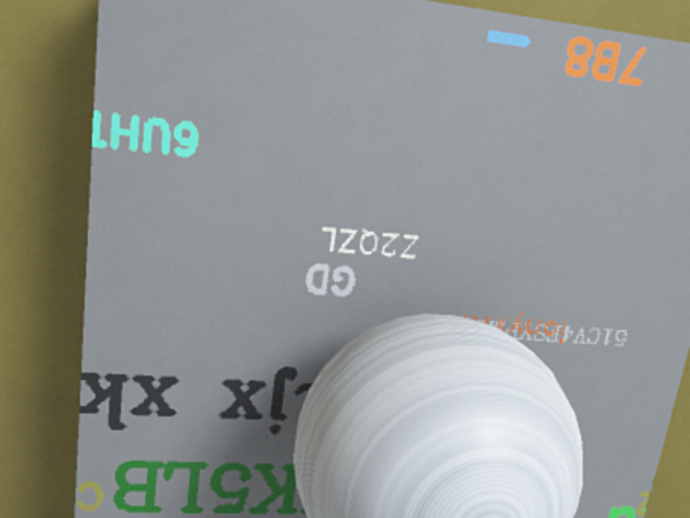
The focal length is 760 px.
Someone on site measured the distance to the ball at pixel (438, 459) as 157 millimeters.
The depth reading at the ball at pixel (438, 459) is 157 millimeters.
